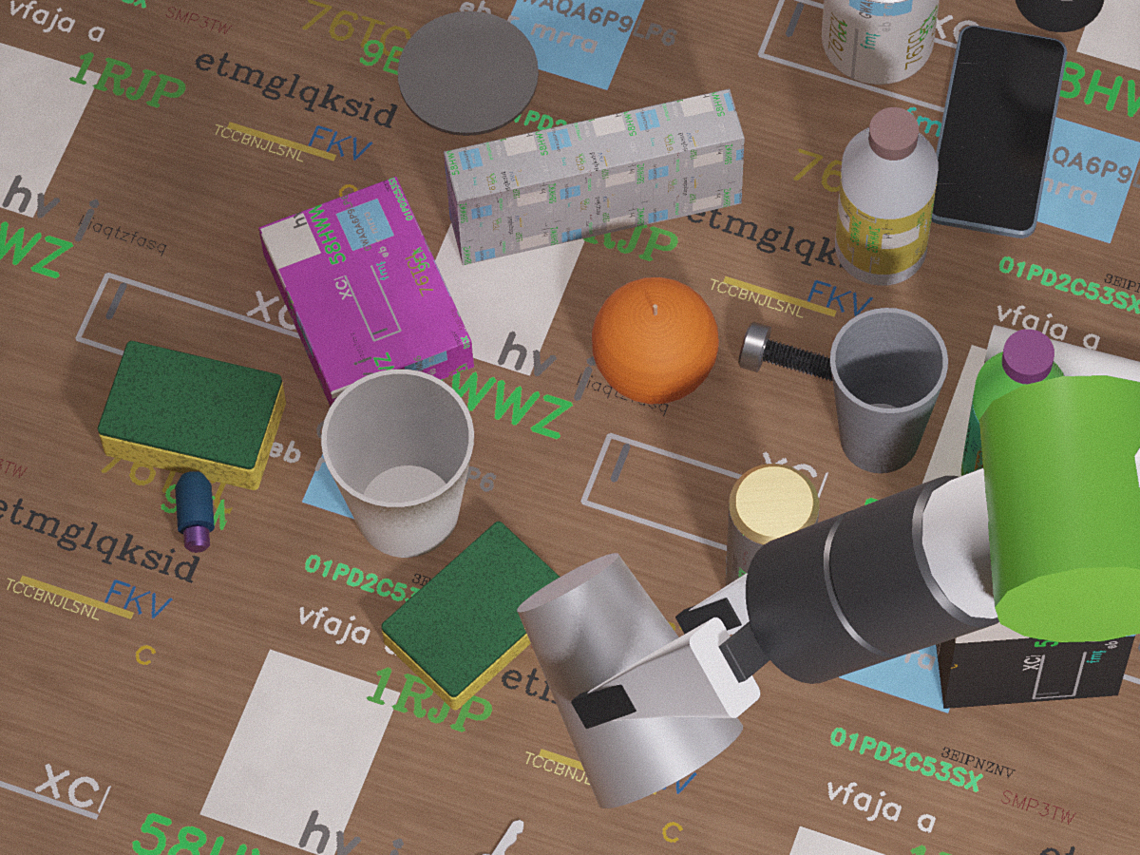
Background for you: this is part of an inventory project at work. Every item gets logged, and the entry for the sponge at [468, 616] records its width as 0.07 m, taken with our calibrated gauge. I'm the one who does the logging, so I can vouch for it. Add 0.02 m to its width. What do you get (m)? 0.09 m
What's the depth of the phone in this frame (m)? 2.6 m
